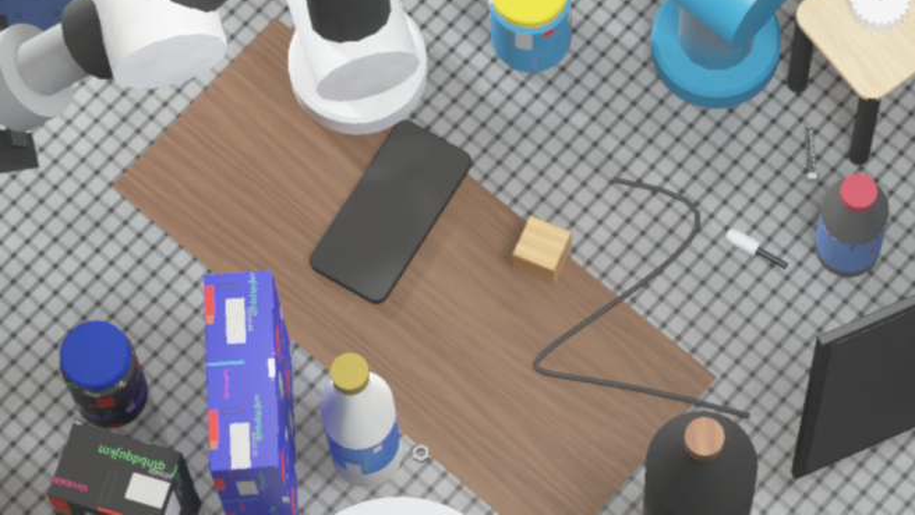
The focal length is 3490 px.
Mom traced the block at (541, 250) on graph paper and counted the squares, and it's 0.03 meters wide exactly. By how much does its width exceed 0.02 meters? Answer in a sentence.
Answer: That would be 0.01 meters.
